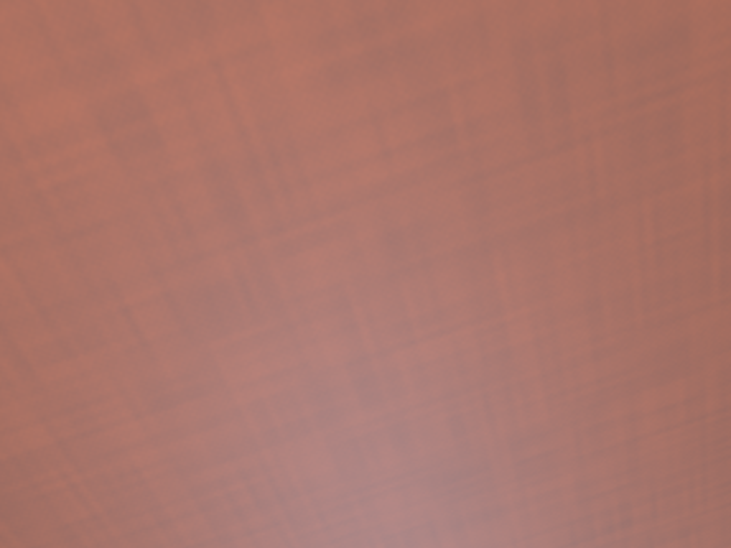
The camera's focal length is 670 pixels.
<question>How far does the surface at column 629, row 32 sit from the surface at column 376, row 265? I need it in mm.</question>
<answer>41 millimetres</answer>
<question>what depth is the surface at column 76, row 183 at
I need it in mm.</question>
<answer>75 millimetres</answer>
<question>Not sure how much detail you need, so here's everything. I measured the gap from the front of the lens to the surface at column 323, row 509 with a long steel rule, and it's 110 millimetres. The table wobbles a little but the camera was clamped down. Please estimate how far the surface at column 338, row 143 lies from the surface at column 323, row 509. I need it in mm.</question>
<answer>62 millimetres</answer>
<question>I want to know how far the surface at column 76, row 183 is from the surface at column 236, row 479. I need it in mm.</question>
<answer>52 millimetres</answer>
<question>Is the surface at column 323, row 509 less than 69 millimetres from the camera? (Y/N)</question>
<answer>N</answer>
